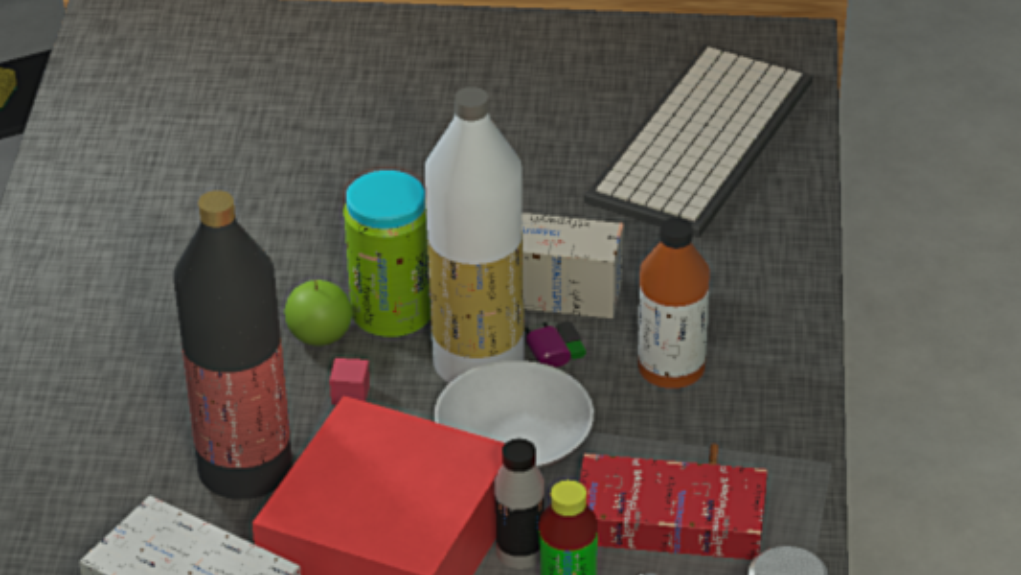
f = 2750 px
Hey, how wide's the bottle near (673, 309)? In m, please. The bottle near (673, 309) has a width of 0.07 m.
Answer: 0.07 m
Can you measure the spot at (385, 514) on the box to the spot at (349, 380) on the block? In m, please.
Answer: roughly 0.26 m
